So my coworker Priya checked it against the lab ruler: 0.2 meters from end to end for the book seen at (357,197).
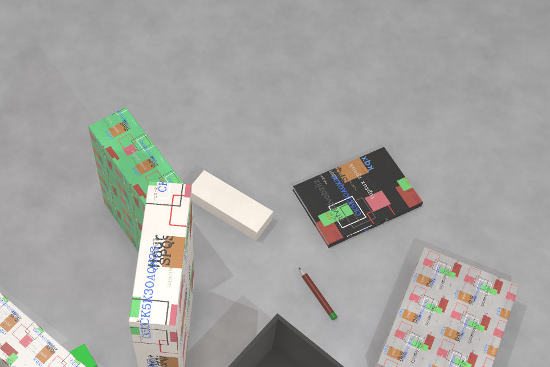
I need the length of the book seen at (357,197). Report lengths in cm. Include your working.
Actual size ≈ 20.0 cm, as given
So the length is 20.0 cm.
